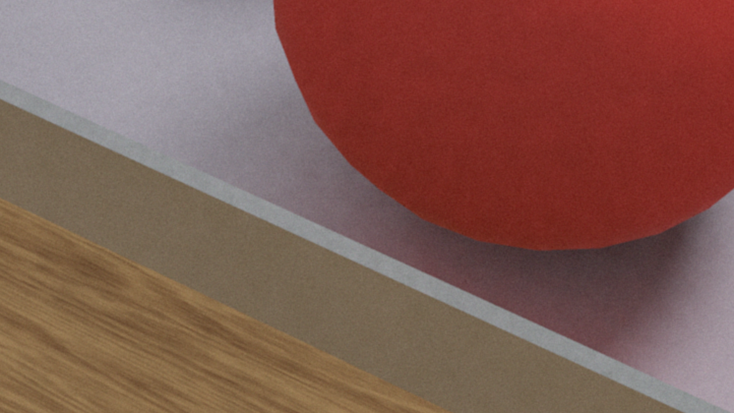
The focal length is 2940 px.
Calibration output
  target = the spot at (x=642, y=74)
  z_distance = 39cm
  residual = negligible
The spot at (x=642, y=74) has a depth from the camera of 39cm.
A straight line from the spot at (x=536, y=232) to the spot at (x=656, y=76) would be 3.3cm long.
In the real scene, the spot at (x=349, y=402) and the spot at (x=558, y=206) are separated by 120.2cm, point to point.
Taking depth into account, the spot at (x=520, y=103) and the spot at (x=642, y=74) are 1.7cm apart.
